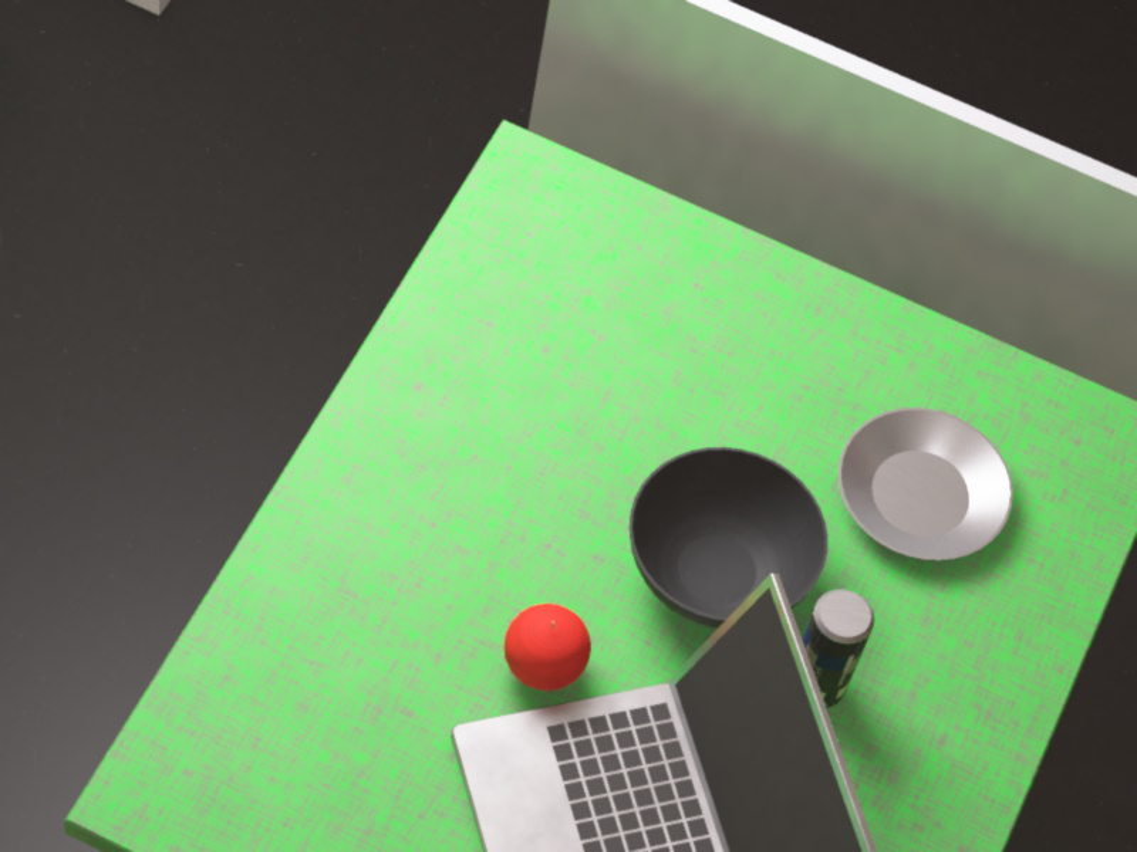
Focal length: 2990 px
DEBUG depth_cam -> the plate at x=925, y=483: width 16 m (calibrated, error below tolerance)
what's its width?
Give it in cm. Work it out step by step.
16 m can't be right, so I'll go by the picture.
Distance from the camera ≈ 279.6 cm
Edge pixels: (839, 483), (1011, 483)
Size in the image = 1011 - 839 = 172 px
Actual size = distance from the camera * size in the image / focal length = 279.6 * 172 / 2990 = 16.1 cm
